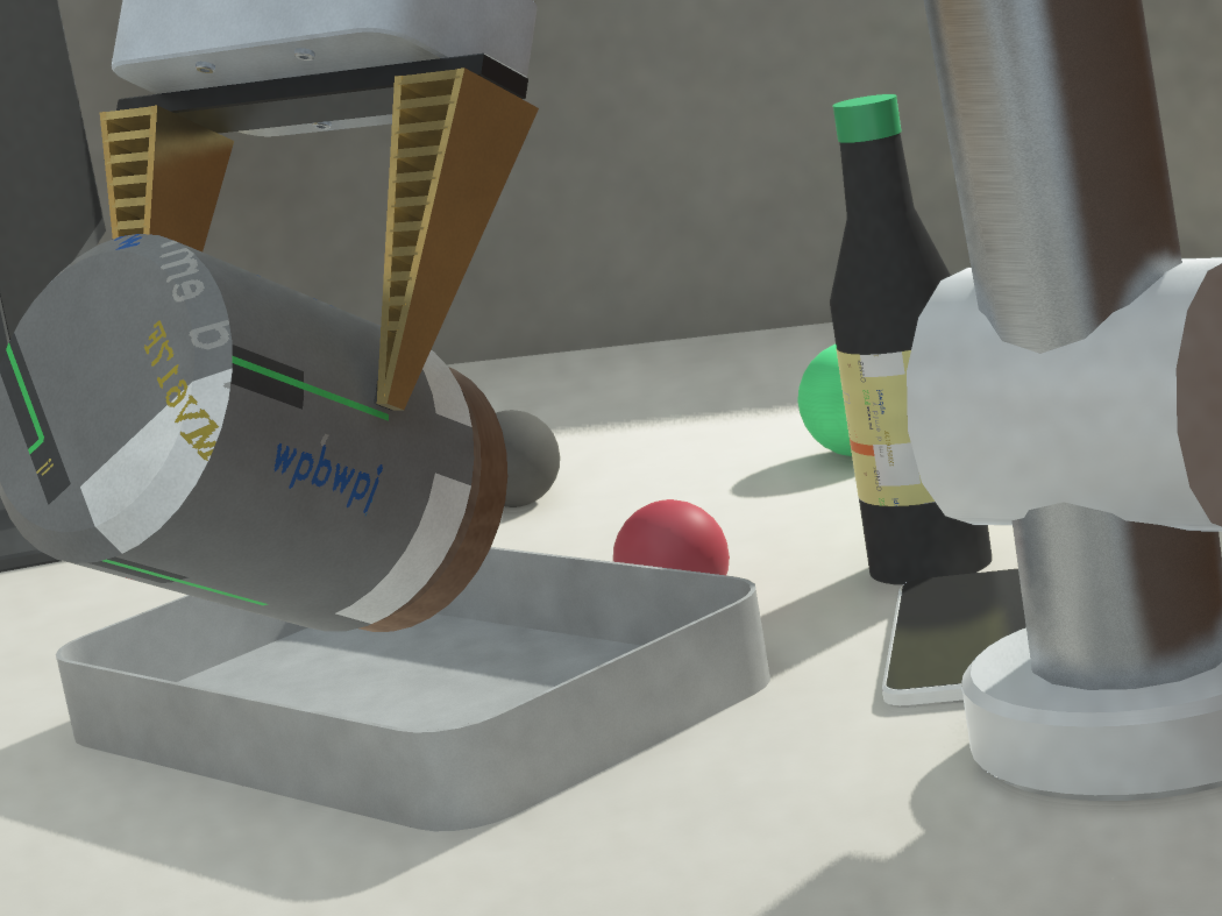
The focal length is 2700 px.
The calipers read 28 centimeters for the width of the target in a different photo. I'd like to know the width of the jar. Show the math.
Distance from the camera ≈ 64.3 cm
Edge pixels: (193, 595), (305, 295)
Apparent size = √((305 − 193)² + (595 − 295)²) = 320 px
Physical size = distance from the camera × apparent size ÷ focal length = 64.3 × 320 ÷ 2700 = 7.6 cm
